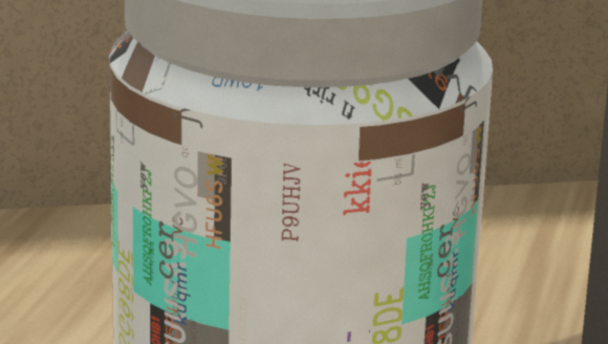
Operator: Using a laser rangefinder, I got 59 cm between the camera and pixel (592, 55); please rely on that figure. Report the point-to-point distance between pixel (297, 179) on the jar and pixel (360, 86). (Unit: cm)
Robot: 2 cm
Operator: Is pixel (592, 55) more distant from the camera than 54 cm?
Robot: Yes
